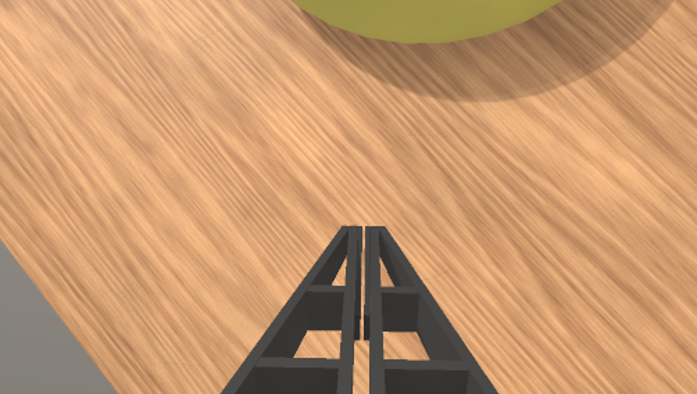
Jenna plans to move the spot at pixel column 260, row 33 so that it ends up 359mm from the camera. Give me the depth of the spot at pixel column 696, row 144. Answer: 227mm.
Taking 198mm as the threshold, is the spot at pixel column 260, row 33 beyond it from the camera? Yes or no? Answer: Yes.
